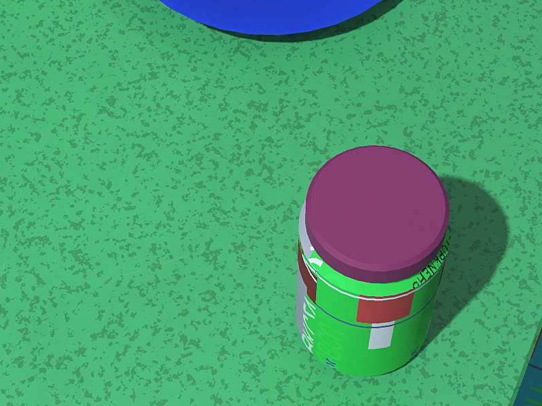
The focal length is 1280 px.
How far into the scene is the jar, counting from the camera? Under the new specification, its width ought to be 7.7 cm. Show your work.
Physical span ≈ 6.2 cm
Opposite edges: (298, 258), (444, 263)
Span in the image = √((444 − 298)² + (263 − 258)²) = 146 px
Distance from the camera = focal length × physical span / span in the image = 1280 × 6.2 / 146 = 54.4 cm
